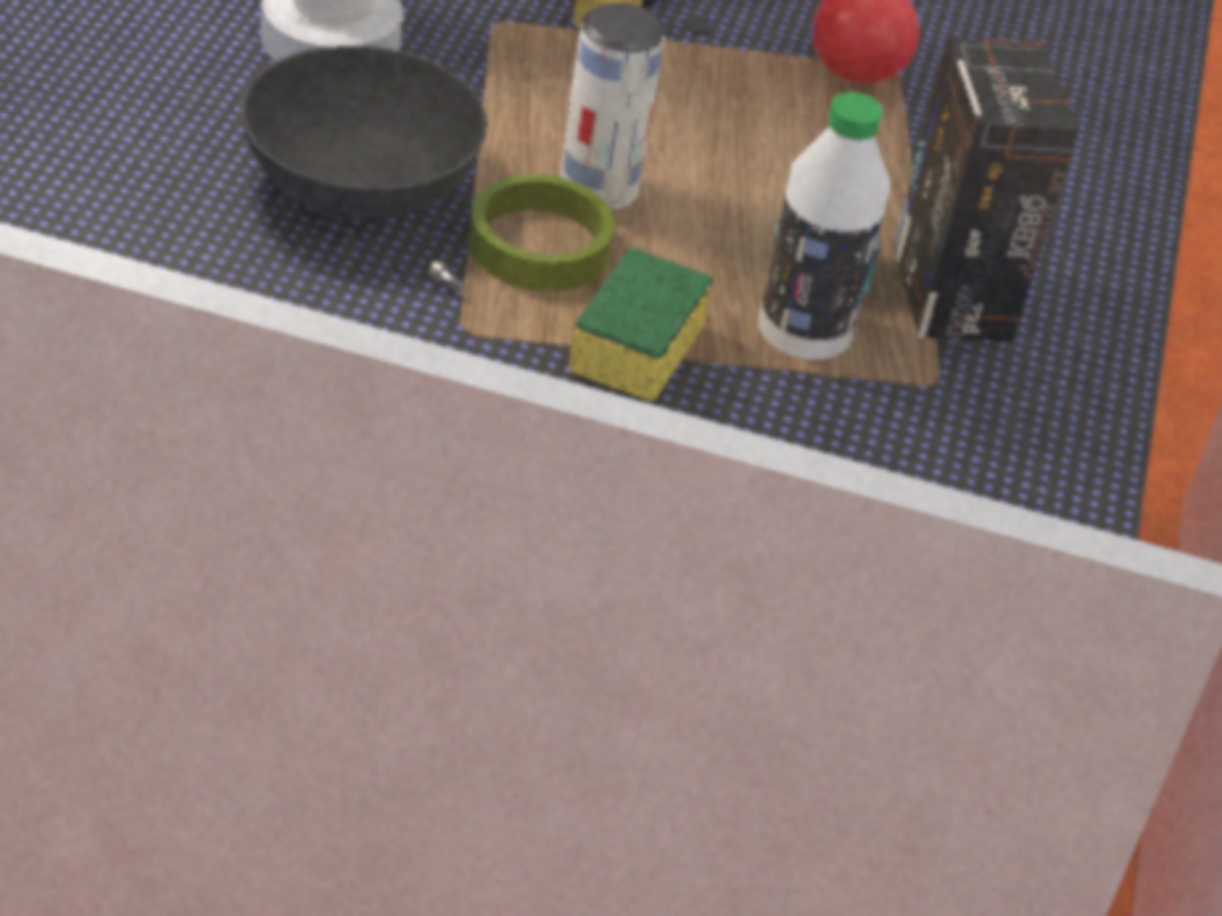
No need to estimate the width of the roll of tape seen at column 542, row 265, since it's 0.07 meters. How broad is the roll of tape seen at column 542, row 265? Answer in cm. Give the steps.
Physical span ~ 7.0 cm, as given
There's nothing to calculate: the width is 7.0 cm.
